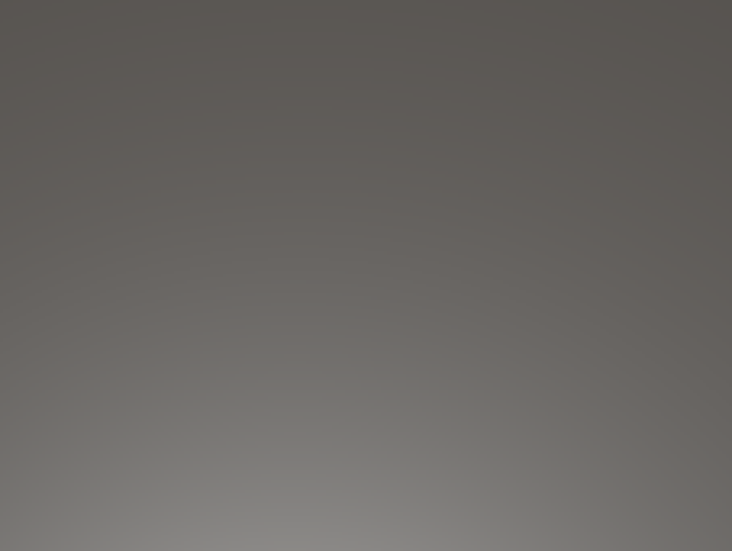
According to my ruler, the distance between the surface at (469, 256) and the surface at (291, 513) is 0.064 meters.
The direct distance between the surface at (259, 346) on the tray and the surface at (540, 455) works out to 0.061 meters.
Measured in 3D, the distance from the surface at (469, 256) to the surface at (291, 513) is 0.064 meters.
